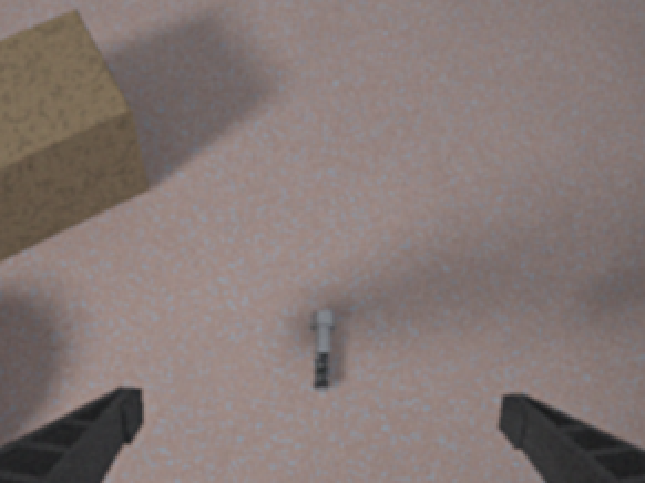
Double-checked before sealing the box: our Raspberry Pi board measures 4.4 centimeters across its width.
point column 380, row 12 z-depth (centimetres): 29.5
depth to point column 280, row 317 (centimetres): 21
